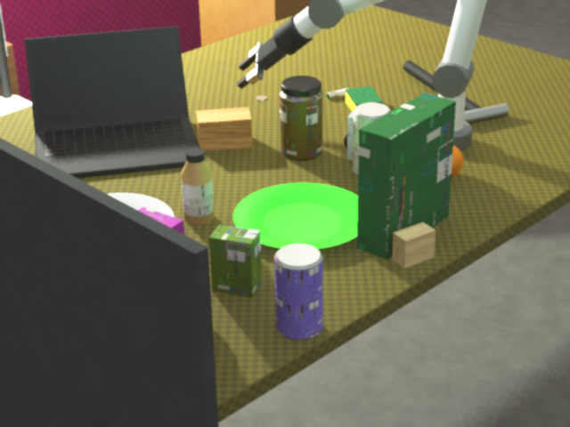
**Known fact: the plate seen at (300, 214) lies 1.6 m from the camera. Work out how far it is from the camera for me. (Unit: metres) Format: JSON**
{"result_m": 1.6}

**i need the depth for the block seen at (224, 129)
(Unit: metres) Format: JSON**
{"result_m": 1.79}

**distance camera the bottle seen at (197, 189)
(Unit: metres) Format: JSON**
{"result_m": 1.56}

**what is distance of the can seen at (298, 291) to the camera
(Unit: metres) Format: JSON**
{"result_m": 1.29}

